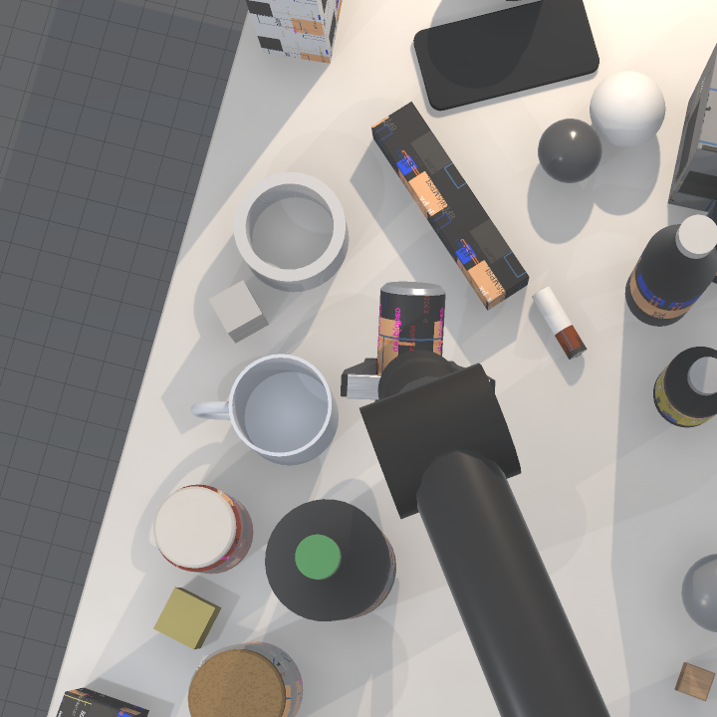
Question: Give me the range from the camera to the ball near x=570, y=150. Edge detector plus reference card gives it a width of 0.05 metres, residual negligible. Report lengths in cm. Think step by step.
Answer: Real size ≈ 5.0 cm (from the question)
Edges: (547, 173), (592, 128)
Size in pixels = √((592 - 547)² + (173 - 128)²) = 64 px
Focal length ≈ 1620 px
Distance = focal length · real size / size in pixels = 1620 · 5.0 / 64 = 126.6 cm
